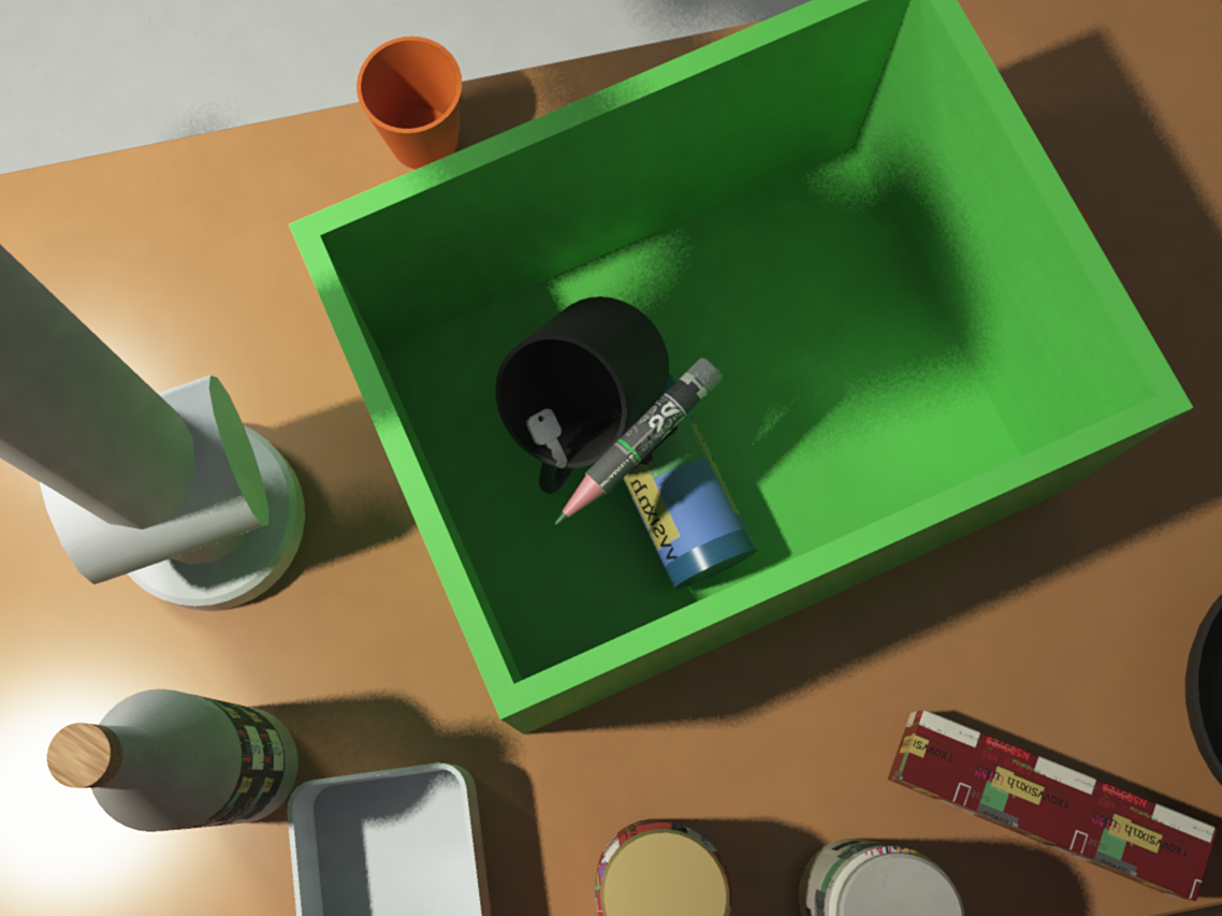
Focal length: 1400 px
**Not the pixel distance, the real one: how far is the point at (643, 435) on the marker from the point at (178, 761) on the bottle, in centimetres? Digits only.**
31.8

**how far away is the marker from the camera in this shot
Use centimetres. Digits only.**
82.6

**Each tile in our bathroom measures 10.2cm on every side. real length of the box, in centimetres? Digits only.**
19.4

